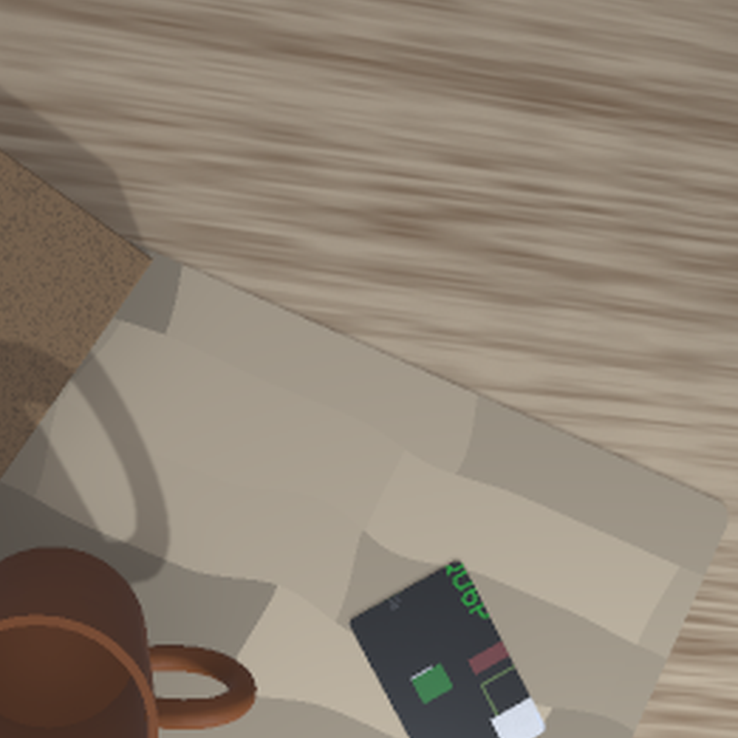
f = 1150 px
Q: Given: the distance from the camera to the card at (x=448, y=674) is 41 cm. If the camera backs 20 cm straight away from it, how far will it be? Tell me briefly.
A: Going by the figure you gave, it's 61 cm.
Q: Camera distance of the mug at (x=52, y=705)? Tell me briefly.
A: The camera is 37.6 cm from the mug at (x=52, y=705).
